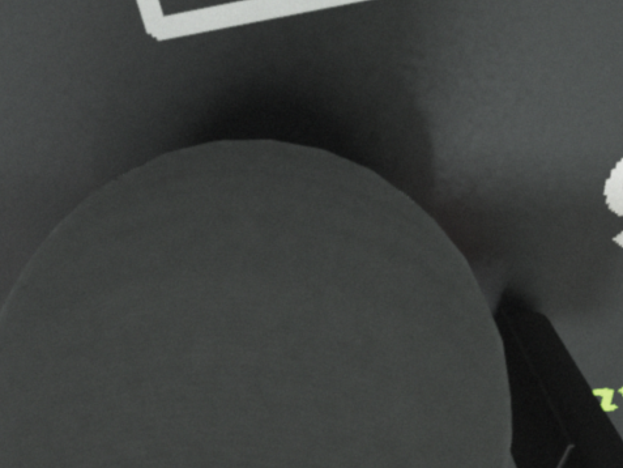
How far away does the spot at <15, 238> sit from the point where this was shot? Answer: 10.5 centimetres.
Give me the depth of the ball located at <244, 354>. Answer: 4.2 centimetres.
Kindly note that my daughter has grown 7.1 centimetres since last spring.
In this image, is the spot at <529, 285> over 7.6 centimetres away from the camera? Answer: Yes.
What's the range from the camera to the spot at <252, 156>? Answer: 5.9 centimetres.
